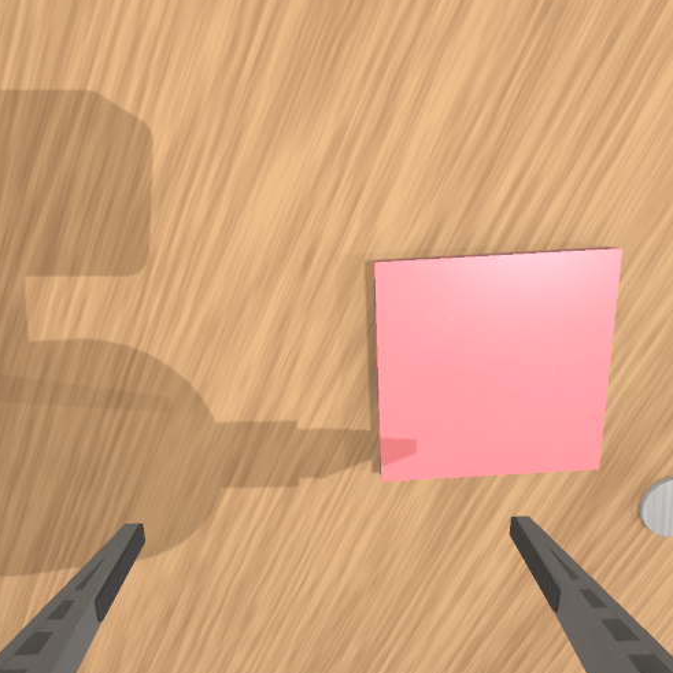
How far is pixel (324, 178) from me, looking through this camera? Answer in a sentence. The camera is separated from pixel (324, 178) by 0.14 metres.
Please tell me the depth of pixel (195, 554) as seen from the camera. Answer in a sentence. The distance from the camera to pixel (195, 554) is 0.171 metres.
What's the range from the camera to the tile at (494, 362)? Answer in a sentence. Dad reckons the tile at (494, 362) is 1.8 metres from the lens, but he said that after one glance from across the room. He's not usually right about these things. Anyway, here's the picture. The depth of the tile at (494, 362) is 0.149 metres.
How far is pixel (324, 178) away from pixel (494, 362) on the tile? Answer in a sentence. In the real scene, pixel (494, 362) on the tile and pixel (324, 178) are separated by 0.075 metres, point to point.
